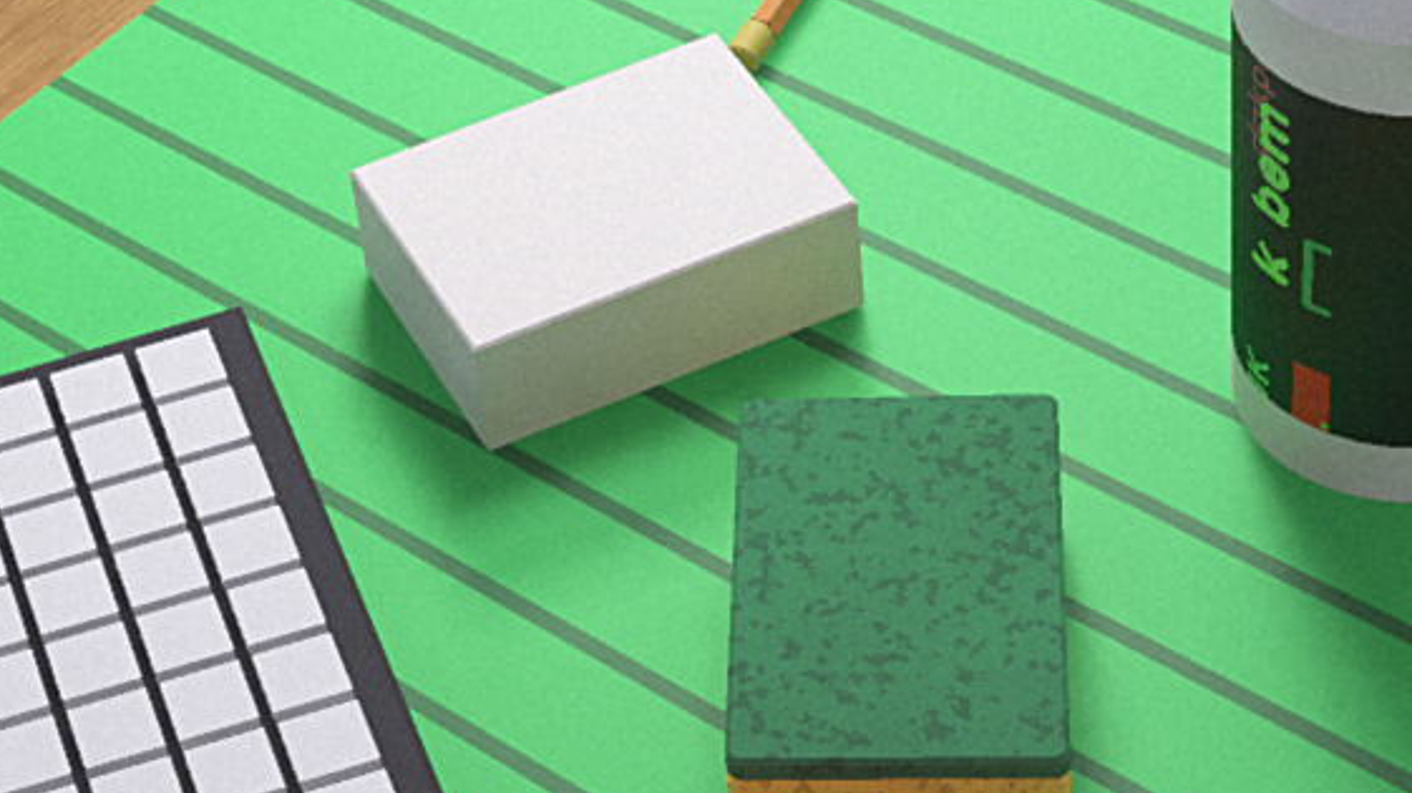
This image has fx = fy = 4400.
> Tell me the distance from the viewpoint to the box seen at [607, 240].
0.921 m.
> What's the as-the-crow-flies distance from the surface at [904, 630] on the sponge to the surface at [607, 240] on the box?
0.131 m.
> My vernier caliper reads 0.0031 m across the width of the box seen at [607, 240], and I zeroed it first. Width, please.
It looks closer to 0.094 m, so I'd double-check that 0.0031 m.
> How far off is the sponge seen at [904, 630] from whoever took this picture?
0.82 m.
